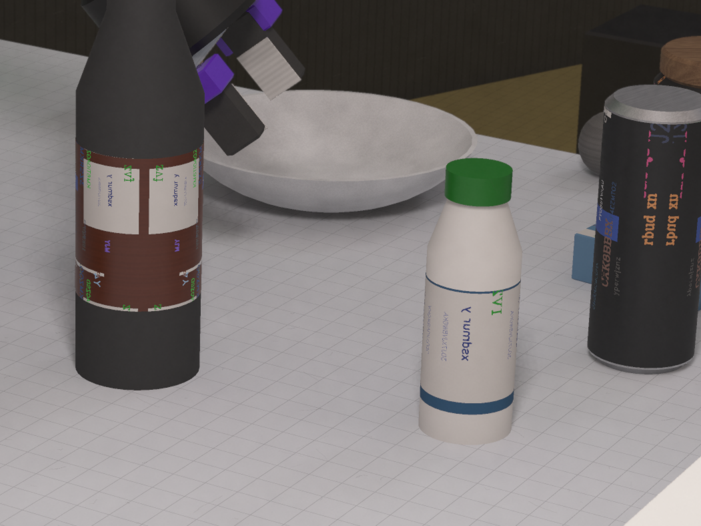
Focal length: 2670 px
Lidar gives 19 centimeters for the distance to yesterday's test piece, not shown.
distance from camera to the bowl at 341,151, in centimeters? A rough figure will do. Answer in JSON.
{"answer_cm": 160}
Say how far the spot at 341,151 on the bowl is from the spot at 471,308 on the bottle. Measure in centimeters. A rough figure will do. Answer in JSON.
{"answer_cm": 42}
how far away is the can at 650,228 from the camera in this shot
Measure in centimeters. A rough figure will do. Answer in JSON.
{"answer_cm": 128}
